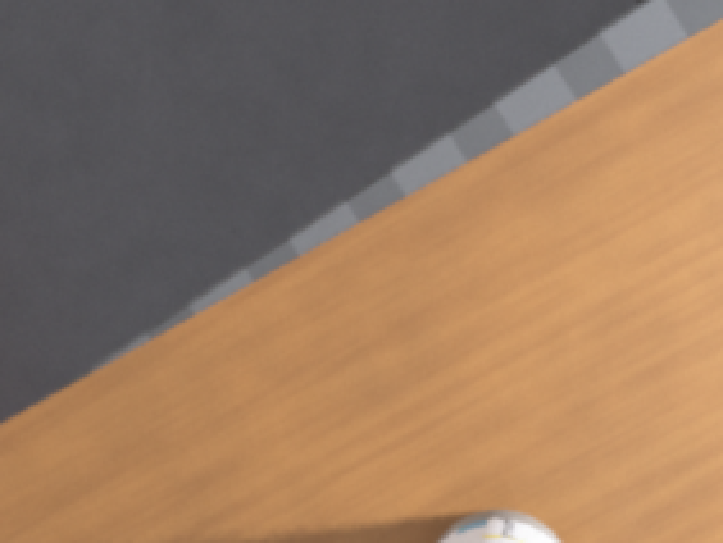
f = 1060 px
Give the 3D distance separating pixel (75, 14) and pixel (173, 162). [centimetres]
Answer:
roughly 22.2 centimeters
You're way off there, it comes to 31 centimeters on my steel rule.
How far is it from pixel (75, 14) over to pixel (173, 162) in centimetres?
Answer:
31 centimeters
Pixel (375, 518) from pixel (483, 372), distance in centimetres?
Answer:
roughly 10.7 centimeters
